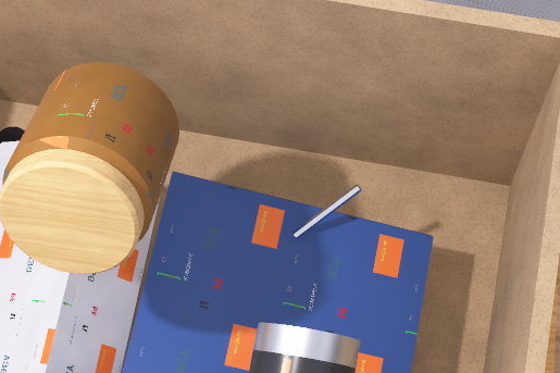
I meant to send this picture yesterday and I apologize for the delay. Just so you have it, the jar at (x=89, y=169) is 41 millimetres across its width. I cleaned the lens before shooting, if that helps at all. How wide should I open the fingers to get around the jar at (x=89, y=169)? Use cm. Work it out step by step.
Real span ≈ 4.1 cm, as given
No estimate is needed, so the answer is 4.1 cm.
